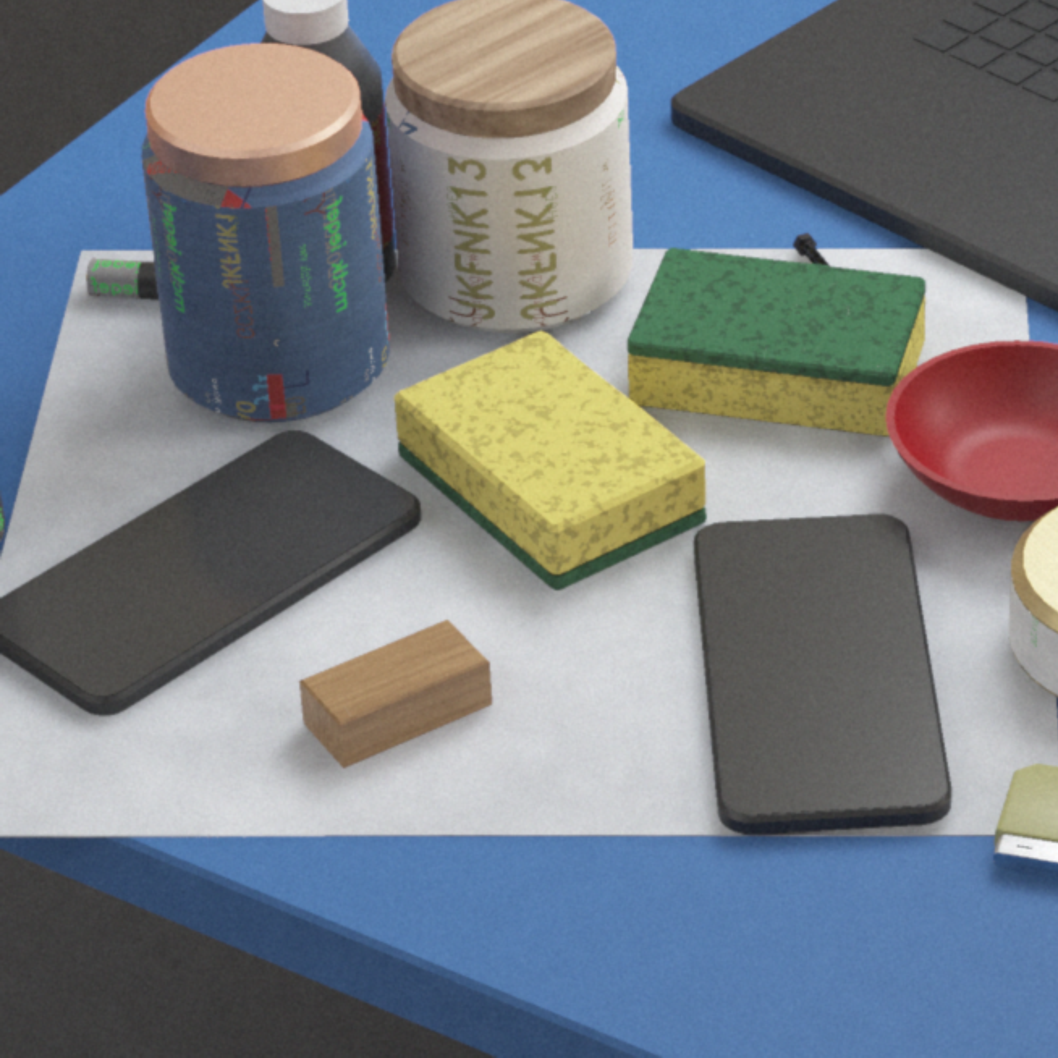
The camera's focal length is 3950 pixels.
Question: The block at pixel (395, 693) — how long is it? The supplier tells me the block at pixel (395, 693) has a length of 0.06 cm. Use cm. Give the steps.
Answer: 0.06 cm can't be right, so I'll go by the picture.
Distance from the camera: about 127.4 cm
Endpoints: (309, 729), (482, 655)
Span in the image = sqrt((482 - 309)^2 + (729 - 655)^2) = 188 px
Real span = distance from the camera * span in the image / focal length = 127.4 * 188 / 3950 = 6.1 cm
